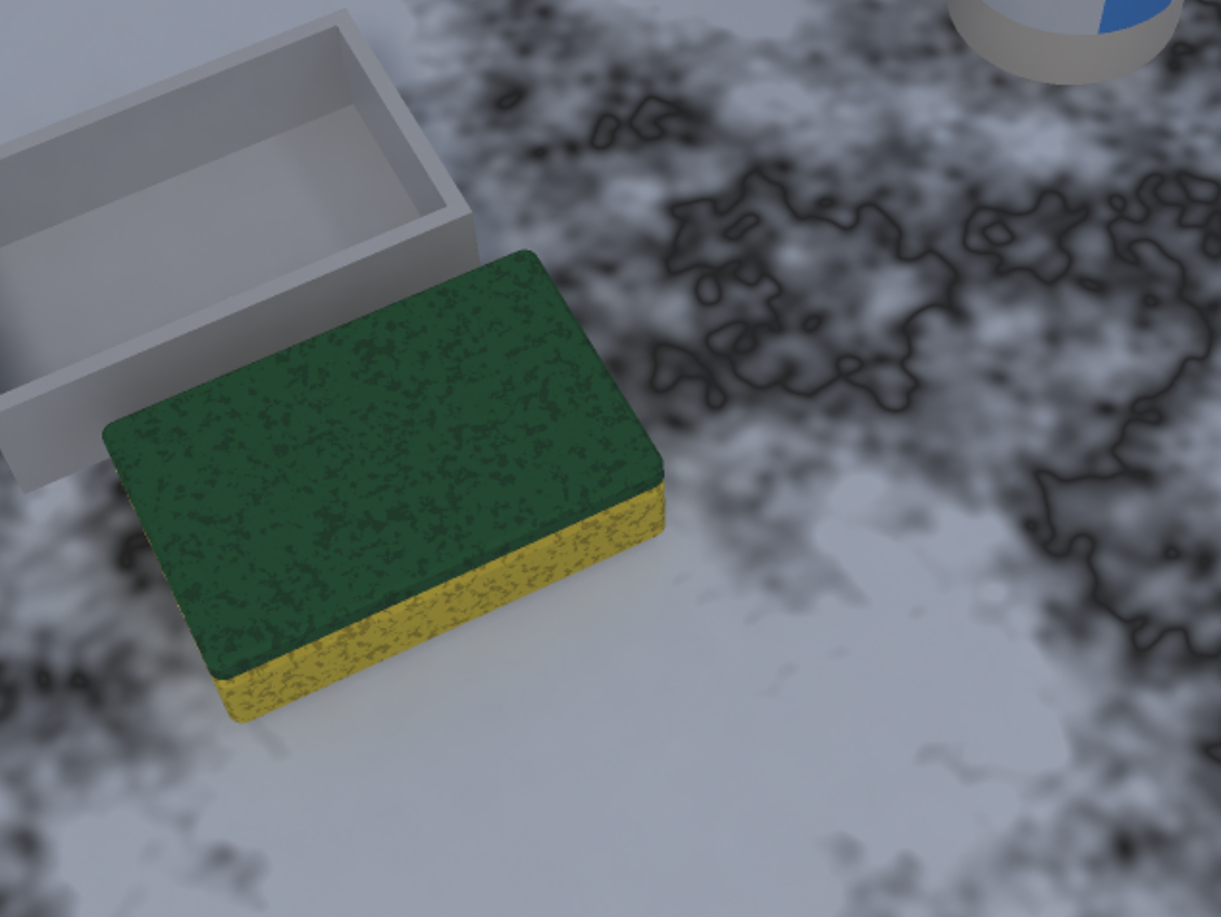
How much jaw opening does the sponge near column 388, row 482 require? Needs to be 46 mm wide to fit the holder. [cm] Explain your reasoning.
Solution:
Distance ≈ 39.3 cm
Endpoints: (328, 331), (461, 622)
Size in the image = sqrt((461 - 328)^2 + (622 - 331)^2) = 320 px
Focal length ≈ 2130 px
Real size = distance * size in the image / focal length = 39.3 * 320 / 2130 = 5.9 cm
